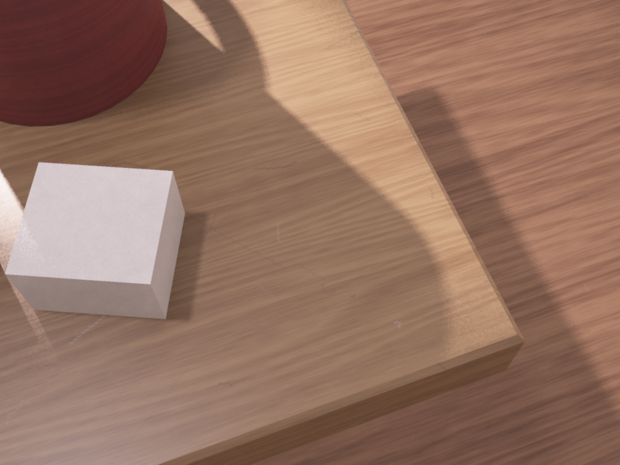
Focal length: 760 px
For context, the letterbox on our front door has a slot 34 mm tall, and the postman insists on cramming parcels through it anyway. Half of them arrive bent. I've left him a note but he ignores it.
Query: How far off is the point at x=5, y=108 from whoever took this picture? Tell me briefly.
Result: Approximately 243 mm.
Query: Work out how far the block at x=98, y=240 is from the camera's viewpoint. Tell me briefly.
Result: Estimated at 203 mm.
